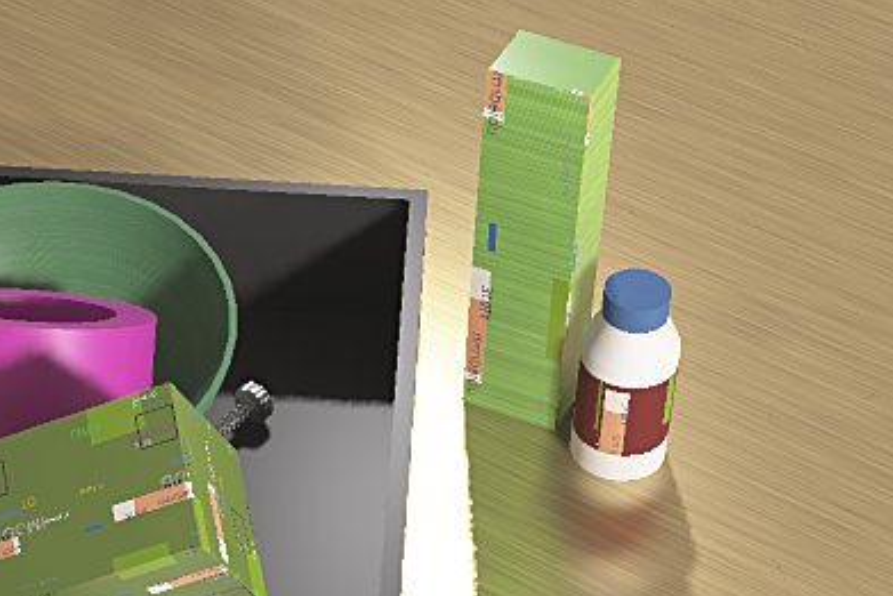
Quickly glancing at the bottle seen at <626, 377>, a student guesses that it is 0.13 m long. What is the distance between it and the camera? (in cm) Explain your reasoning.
True size ~ 10.0 cm
Edge pixels: (614, 479), (640, 270)
Size in pixels = sqrt((640 - 614)**2 + (479 - 270)**2) = 211 px
Focal length ~ 2790 px
Depth = focal length * true size / size in pixels = 2790 * 10.0 / 211 = 132.2 cm
